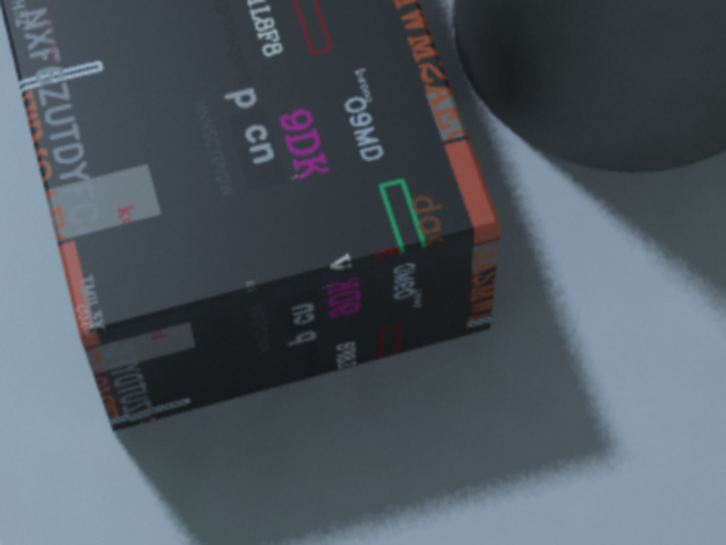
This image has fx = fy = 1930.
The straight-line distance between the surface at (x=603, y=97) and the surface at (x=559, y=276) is 3.7 centimetres.
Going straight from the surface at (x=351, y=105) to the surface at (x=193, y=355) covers 5.3 centimetres.
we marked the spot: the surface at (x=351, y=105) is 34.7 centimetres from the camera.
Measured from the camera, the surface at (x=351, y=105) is 34.7 centimetres away.
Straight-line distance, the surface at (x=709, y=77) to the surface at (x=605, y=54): 2.2 centimetres.
